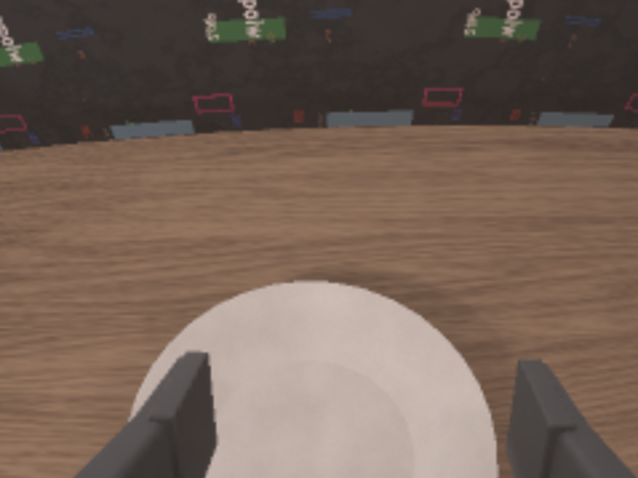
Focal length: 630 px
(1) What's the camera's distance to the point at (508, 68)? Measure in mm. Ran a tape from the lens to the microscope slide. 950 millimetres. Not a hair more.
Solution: 790 millimetres.
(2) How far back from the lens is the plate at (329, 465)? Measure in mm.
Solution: 396 millimetres.
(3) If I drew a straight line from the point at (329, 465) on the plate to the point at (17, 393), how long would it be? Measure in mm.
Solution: 239 millimetres.
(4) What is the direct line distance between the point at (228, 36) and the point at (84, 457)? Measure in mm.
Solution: 521 millimetres.
